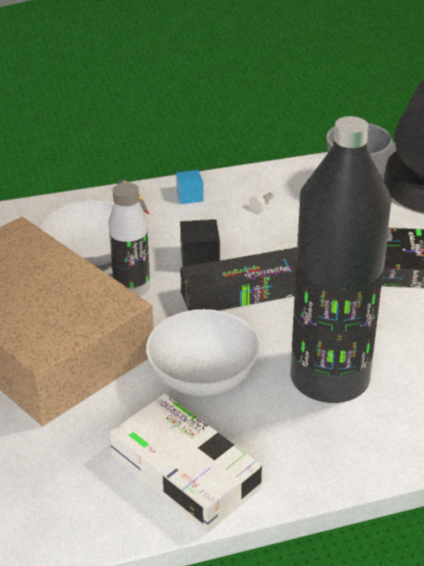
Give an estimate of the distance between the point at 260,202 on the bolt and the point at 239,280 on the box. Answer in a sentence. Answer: The Euclidean distance from the point at 260,202 on the bolt to the point at 239,280 on the box measures 0.197 m.
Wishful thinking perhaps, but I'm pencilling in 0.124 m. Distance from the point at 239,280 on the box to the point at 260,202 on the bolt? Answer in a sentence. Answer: Measured in 3D, the distance from the point at 260,202 on the bolt to the point at 239,280 on the box is 0.197 m.
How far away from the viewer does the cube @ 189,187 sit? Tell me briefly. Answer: The depth of the cube @ 189,187 is 1.342 m.
